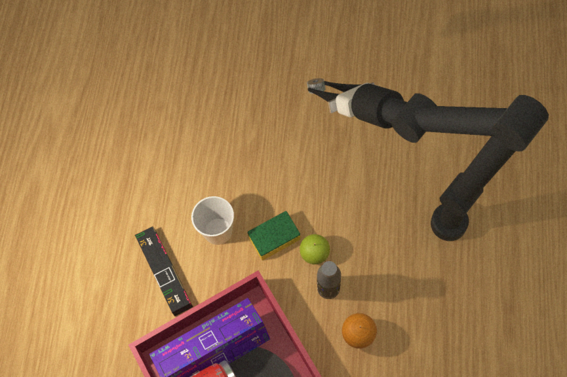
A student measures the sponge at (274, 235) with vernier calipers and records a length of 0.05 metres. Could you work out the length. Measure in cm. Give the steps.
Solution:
Actual span = 5.0 cm (given)
Answer: 5.0 cm
